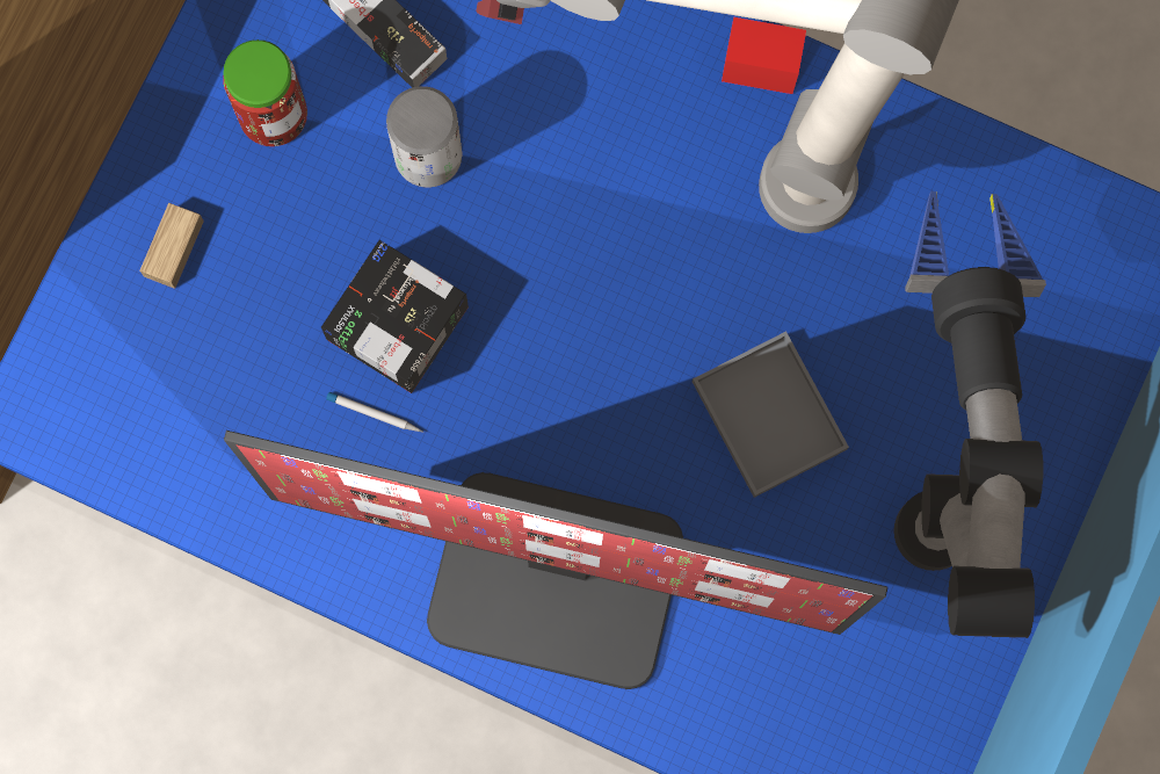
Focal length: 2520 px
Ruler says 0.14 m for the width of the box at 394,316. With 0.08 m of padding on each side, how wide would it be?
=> 0.3 m
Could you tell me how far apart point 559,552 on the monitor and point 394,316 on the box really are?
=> 0.47 m
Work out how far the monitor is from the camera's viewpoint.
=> 2.82 m
